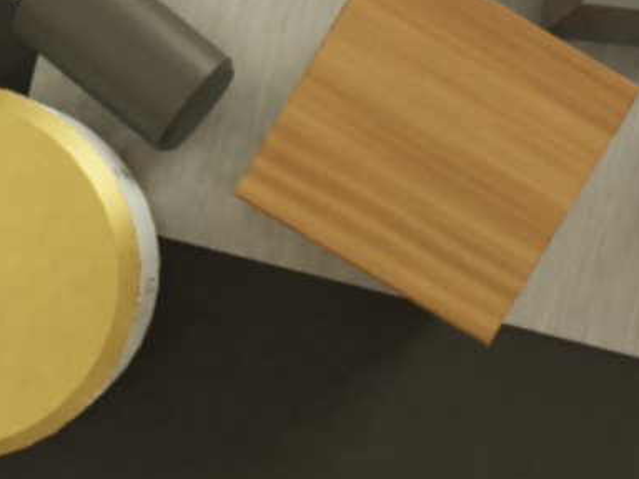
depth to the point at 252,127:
23.5 cm.
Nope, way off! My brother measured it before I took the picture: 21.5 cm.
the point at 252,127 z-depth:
21.5 cm.
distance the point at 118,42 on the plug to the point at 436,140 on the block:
7.1 cm.
